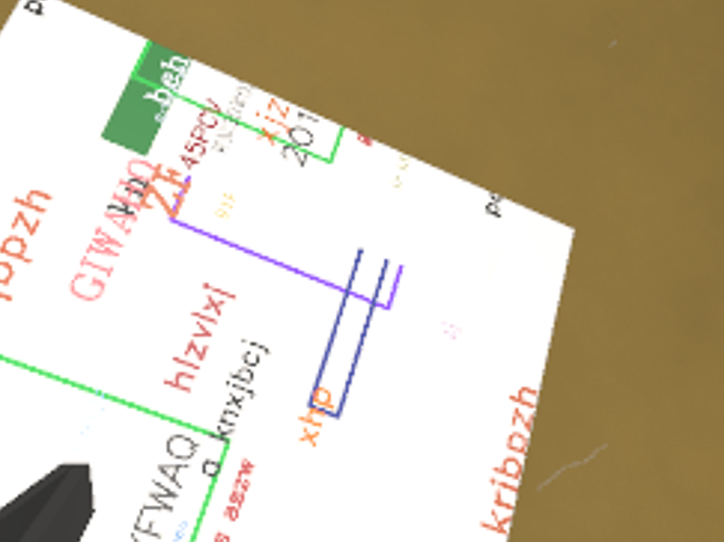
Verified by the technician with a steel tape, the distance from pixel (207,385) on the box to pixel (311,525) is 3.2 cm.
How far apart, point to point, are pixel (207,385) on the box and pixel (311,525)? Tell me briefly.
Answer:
The vector from pixel (207,385) on the box to pixel (311,525) has a length of 3.2 cm.
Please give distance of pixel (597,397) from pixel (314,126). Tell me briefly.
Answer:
A string stretched from pixel (597,397) to pixel (314,126) would measure 10.1 cm.
